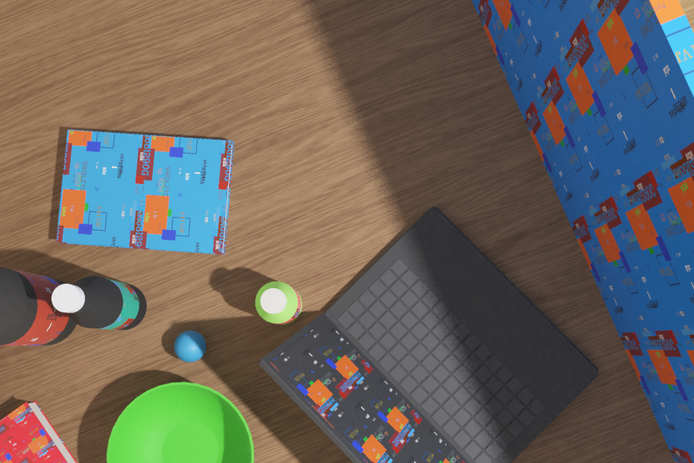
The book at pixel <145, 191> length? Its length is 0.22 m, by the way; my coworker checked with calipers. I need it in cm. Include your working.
Actual size = 22.0 cm (as stated)
Answer: 22.0 cm
